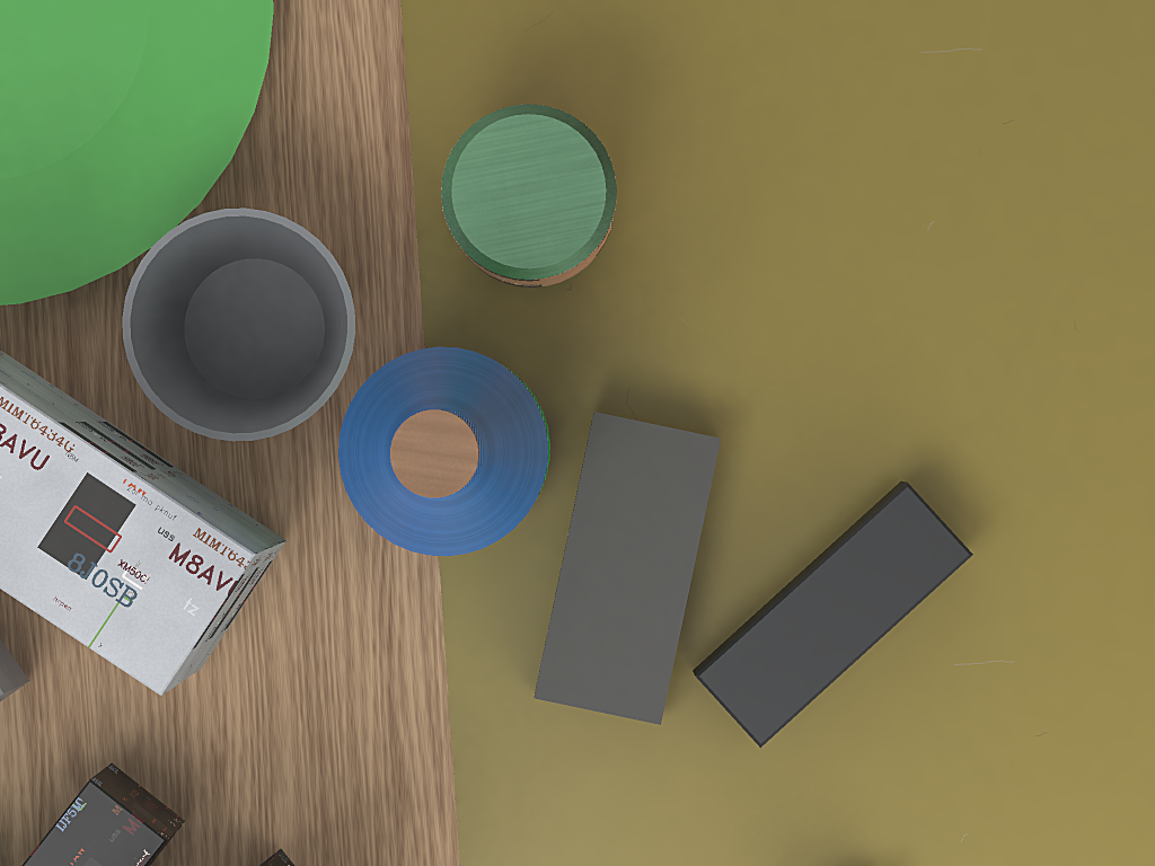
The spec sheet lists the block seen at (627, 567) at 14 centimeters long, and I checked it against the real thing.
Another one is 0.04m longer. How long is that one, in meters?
0.18m.
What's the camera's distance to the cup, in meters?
2.5m.
